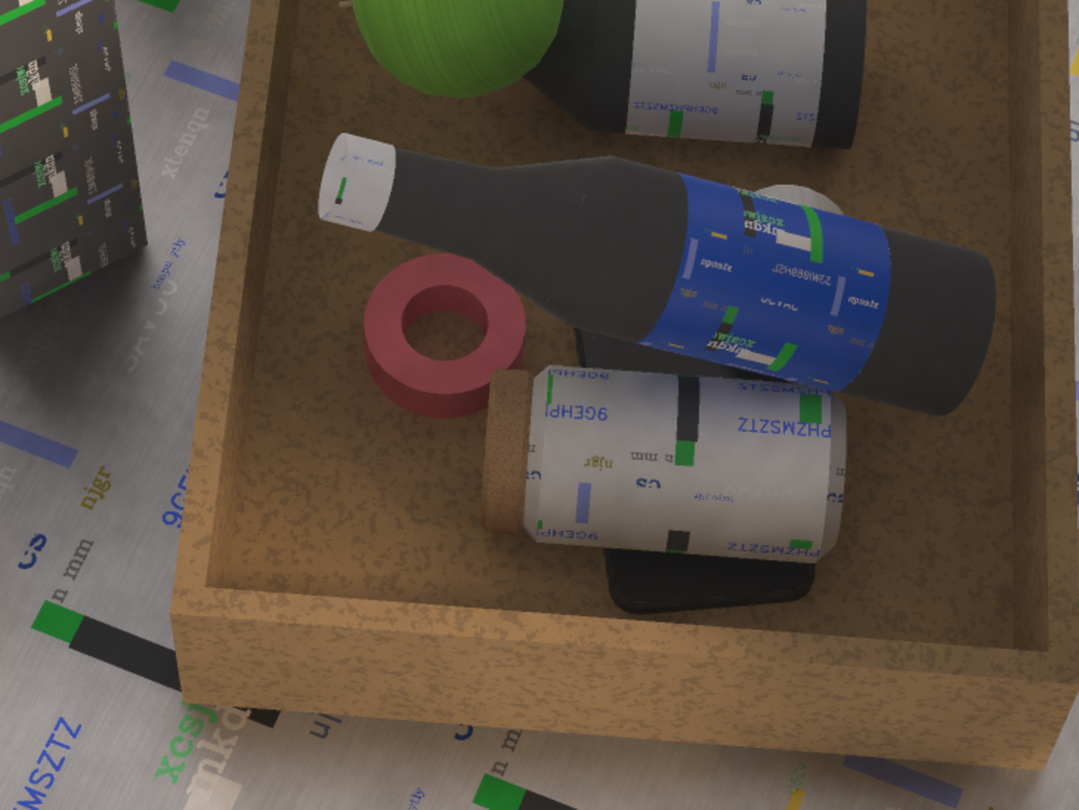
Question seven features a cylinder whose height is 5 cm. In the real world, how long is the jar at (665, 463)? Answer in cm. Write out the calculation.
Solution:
Depth ≈ 112.7 cm
Endpoints: (485, 449), (844, 476)
Span in pixels = sqrt((844 - 485)^2 + (476 - 449)^2) = 360 px
Focal length ≈ 3280 px
Actual span = depth * span in pixels / focal length = 112.7 * 360 / 3280 = 12.4 cm
